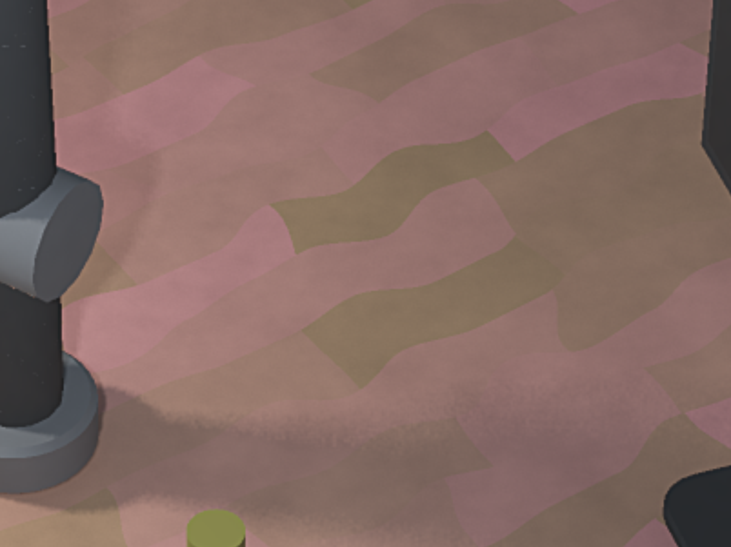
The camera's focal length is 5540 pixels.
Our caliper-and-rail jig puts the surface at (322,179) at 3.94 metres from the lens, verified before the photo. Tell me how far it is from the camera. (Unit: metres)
3.94 metres.
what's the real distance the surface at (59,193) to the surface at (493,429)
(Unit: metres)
Roughly 0.38 metres.
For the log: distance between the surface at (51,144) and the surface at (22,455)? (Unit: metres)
Roughly 0.25 metres.
